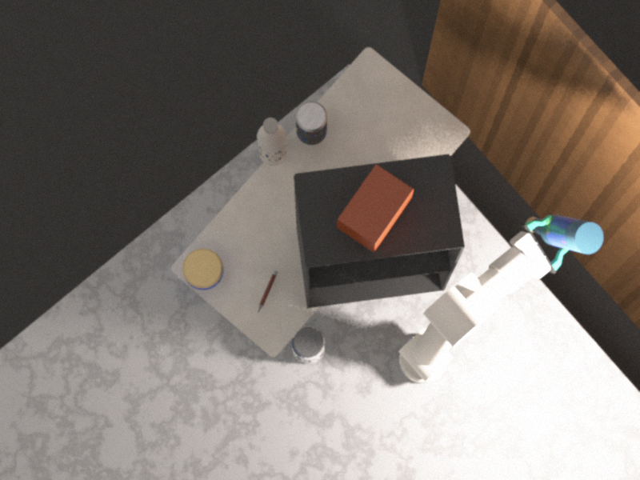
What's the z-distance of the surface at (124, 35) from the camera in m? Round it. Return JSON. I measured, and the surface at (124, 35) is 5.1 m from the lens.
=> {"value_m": 5.1}
